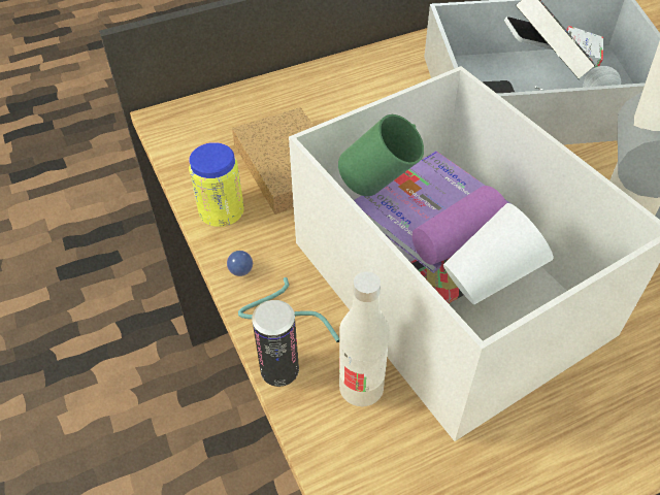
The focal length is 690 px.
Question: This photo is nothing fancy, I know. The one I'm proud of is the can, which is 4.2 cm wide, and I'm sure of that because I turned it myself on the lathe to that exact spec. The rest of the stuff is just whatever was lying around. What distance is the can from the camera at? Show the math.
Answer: Physical size = 4.2 cm (given)
Edges: (256, 345), (296, 341)
Size in the image = √((296 - 256)² + (345 - 341)²) = 40 px
Depth = focal length × physical size / size in the image = 690 × 4.2 / 40 = 72.5 cm
